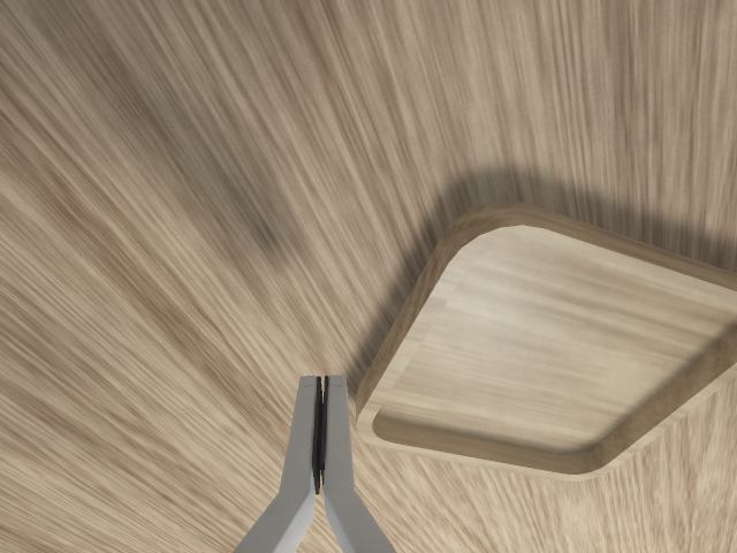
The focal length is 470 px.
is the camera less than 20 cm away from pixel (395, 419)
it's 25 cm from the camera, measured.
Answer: no
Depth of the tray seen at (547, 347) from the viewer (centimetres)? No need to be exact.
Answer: 22 cm
